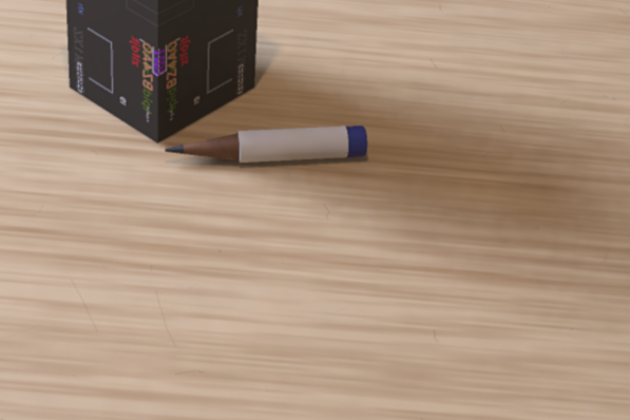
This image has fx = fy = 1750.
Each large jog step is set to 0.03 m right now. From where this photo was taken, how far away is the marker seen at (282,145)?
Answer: The z-distance from the camera to the marker seen at (282,145) is 0.91 m.
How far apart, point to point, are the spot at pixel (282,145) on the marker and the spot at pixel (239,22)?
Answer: Measured in 3D, the distance from the spot at pixel (282,145) on the marker to the spot at pixel (239,22) is 0.07 m.
